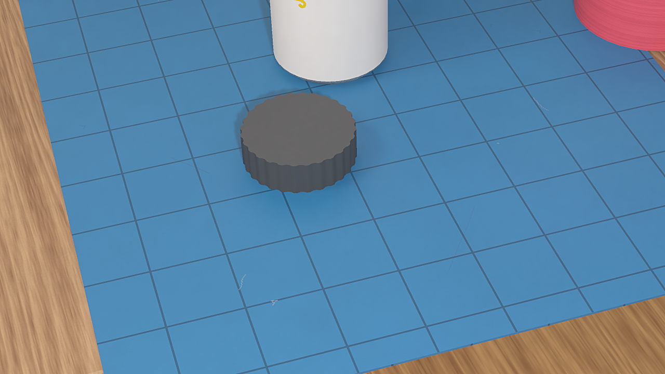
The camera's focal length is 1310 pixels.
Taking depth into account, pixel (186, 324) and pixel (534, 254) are 17 cm apart.
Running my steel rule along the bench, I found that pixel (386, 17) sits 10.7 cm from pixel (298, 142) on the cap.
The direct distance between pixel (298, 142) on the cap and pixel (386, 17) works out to 10.7 cm.
